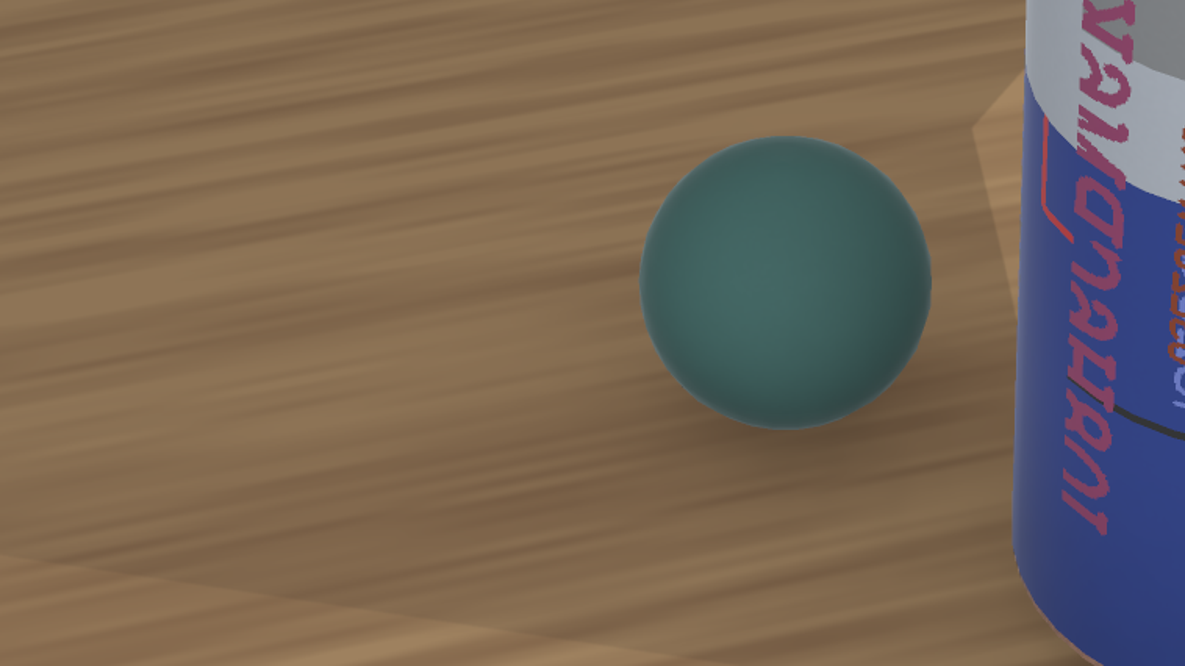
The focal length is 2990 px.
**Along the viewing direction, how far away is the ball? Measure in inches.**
13.7 inches

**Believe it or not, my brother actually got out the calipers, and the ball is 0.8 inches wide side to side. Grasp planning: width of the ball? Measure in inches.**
0.8 inches

